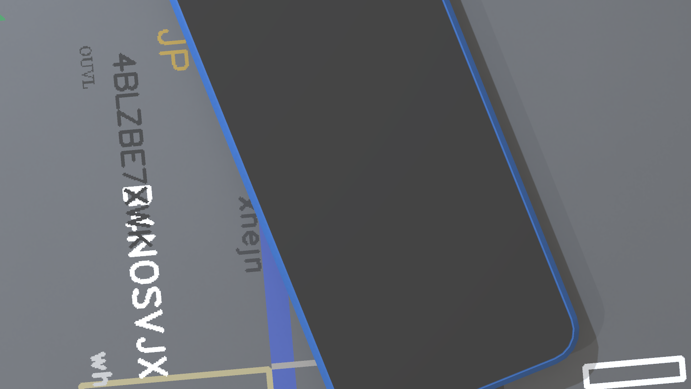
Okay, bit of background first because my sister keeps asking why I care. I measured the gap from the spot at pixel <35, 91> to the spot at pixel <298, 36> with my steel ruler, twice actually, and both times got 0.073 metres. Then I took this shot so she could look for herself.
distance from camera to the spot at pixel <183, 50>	0.433 metres
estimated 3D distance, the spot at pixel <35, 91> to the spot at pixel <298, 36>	0.073 metres
